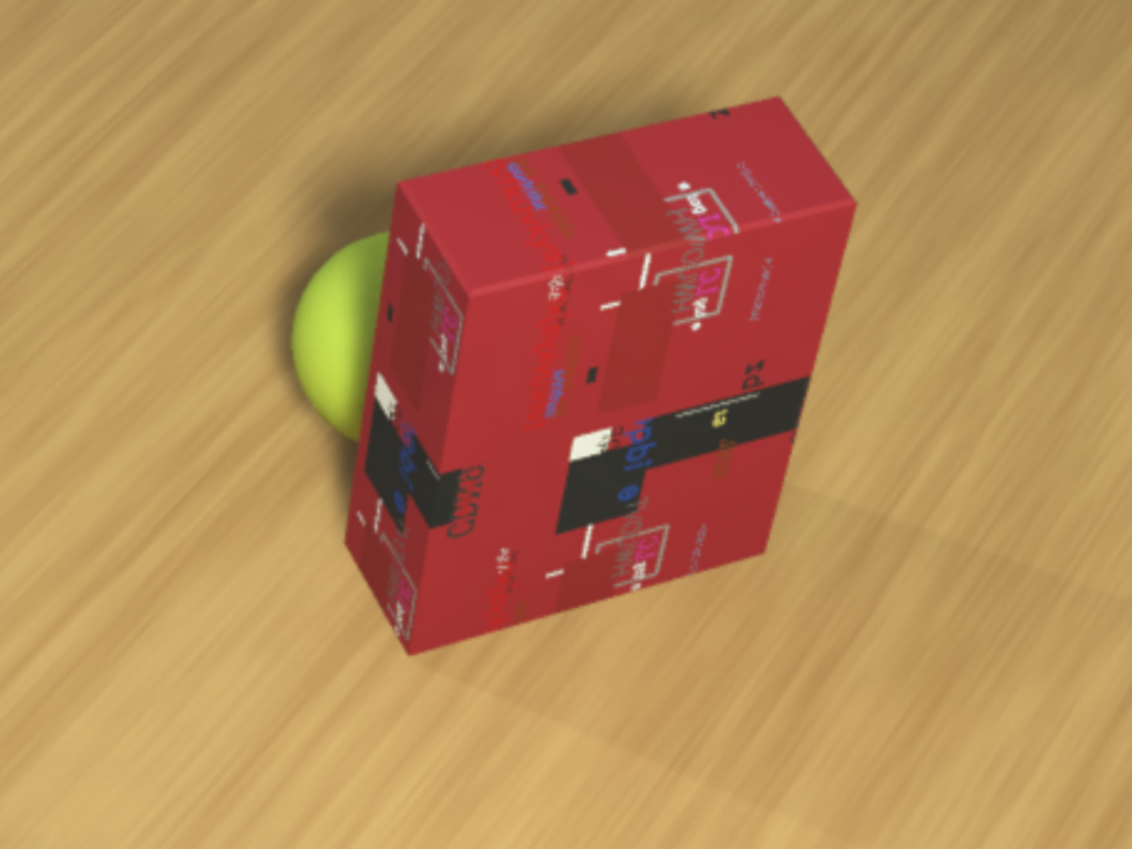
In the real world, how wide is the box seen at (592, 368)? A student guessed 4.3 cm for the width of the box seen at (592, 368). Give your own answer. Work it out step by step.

Distance from the camera ≈ 64.3 cm
Opposite edges: (360, 428), (825, 324)
Size in the image = sqrt((825 - 360)^2 + (428 - 324)^2) = 476 px
Focal length ≈ 3760 px
True size = distance from the camera * size in the image / focal length = 64.3 * 476 / 3760 = 8.1 cm
